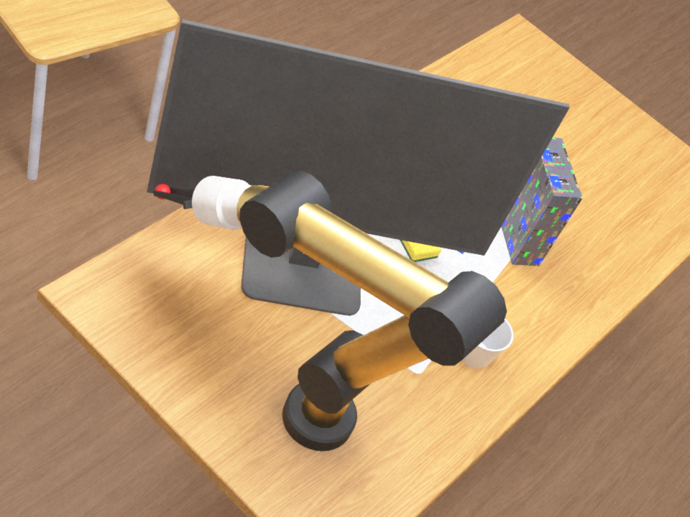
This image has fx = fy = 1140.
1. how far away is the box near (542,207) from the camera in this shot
2.14 metres
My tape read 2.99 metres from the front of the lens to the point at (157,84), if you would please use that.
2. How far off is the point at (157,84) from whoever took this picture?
2.99 metres
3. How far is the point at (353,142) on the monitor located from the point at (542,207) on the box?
0.44 metres
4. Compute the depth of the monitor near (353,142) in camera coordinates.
1.71 metres
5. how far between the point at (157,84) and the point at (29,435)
0.99 metres
